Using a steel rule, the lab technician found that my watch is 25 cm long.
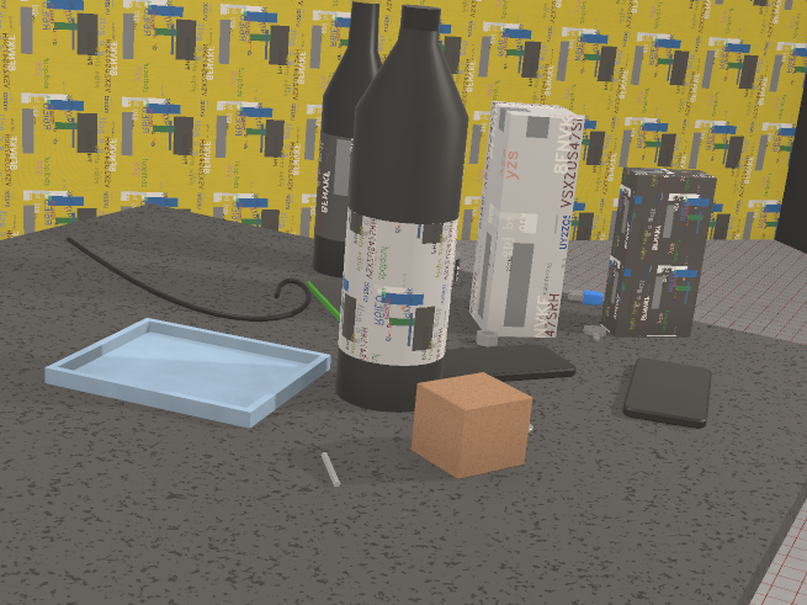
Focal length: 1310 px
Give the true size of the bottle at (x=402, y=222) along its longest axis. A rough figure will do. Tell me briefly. The longest visible dimension of the bottle at (x=402, y=222) is 31 cm.
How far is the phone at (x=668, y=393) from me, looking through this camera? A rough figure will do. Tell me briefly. The distance between the lens and the phone at (x=668, y=393) is 113 cm.
